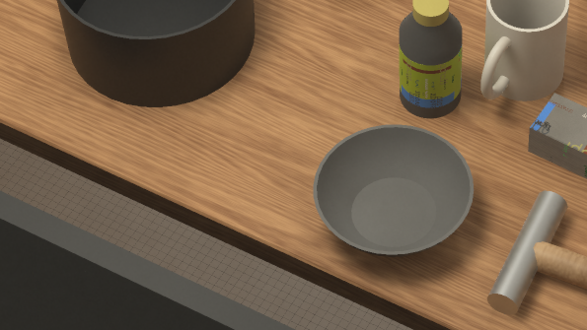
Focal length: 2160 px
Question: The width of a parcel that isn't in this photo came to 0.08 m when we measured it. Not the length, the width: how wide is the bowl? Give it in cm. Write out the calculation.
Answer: Depth ≈ 177.6 cm
Opposite edges: (314, 190), (473, 190)
Size in the image = 473 - 314 = 159 px
Actual size = depth × size in the image / focal length = 177.6 × 159 / 2160 = 13.1 cm
